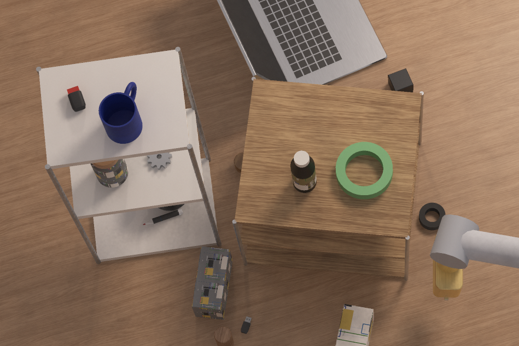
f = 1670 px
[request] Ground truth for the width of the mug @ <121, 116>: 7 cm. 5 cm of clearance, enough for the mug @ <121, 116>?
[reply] no
